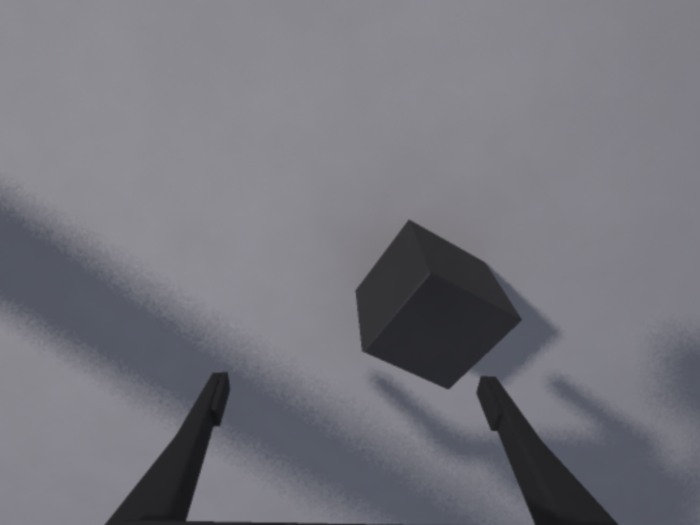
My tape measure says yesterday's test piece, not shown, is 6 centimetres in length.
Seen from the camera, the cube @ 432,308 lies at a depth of 16.5 centimetres.
